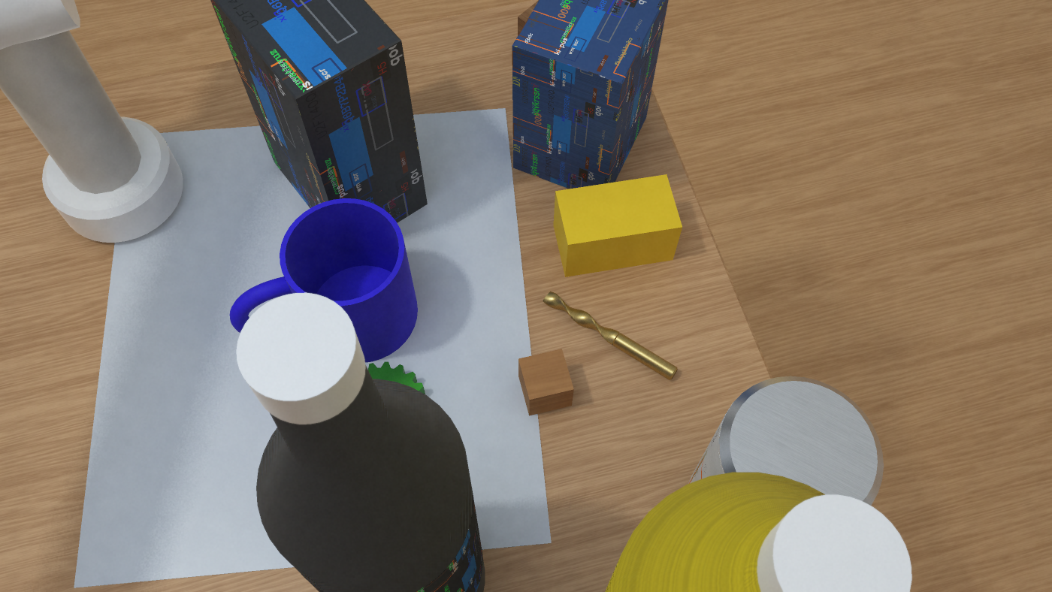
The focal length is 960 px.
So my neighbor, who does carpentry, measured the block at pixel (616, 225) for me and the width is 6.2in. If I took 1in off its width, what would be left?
5.2in.
